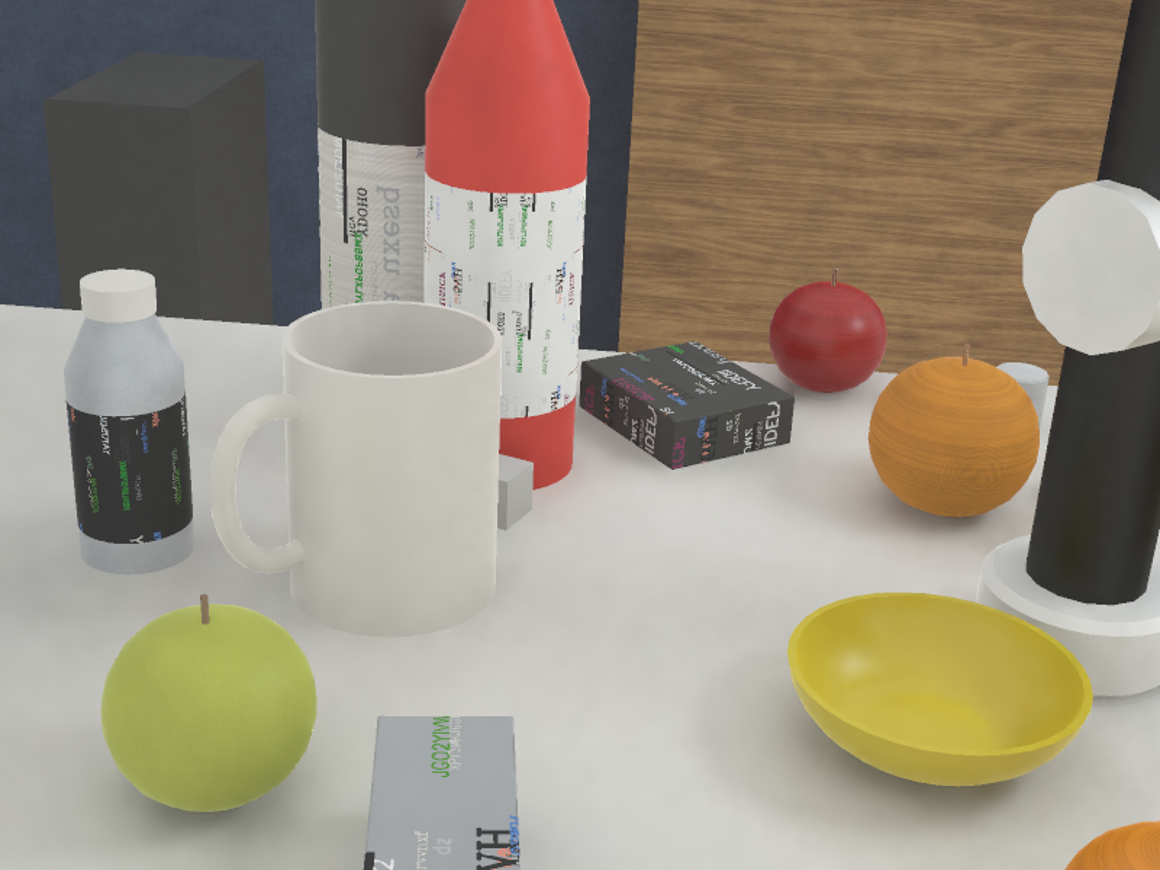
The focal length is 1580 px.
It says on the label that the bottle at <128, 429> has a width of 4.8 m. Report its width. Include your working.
4.8 m can't be right, so I'll go by the picture.
Distance ≈ 66.6 cm
Edge pixels: (69, 425), (186, 417)
Size in pixels = √((186 - 69)² + (425 - 417)²) = 117 px
Real size = distance · size in pixels / focal length = 66.6 · 117 / 1580 = 4.9 cm
